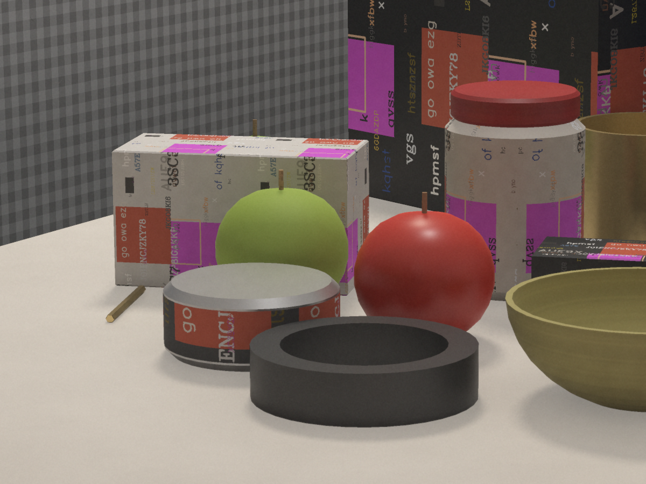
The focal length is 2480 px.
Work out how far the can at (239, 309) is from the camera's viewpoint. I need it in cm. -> 114.7
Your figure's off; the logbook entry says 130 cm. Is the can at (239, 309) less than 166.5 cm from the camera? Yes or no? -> yes
